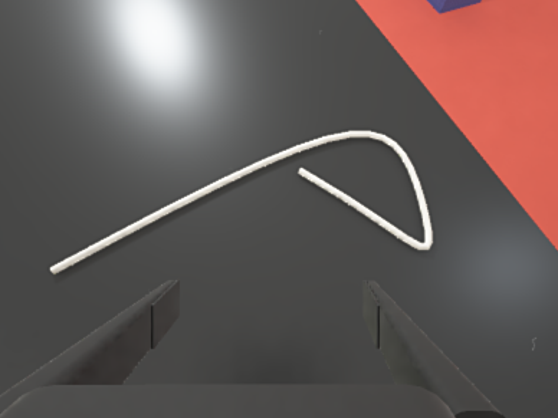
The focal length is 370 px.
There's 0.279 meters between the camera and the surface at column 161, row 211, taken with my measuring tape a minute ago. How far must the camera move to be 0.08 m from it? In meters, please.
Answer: 0.199 m.
